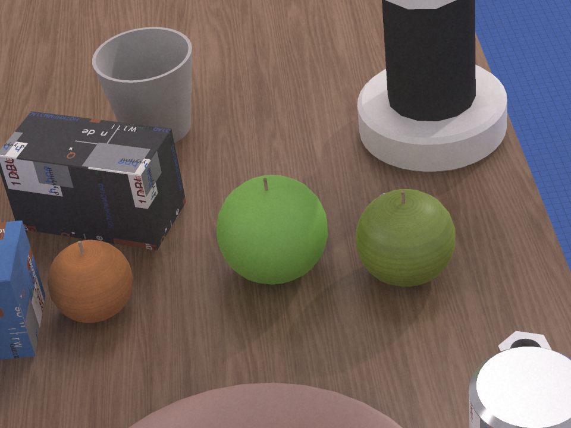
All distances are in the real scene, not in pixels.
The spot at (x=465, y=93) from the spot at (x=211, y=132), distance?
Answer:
22.6 centimeters.
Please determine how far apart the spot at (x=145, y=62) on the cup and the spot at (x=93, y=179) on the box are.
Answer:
18.6 centimeters.
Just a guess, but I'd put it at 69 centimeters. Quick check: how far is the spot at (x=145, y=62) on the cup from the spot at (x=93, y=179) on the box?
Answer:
18.6 centimeters.
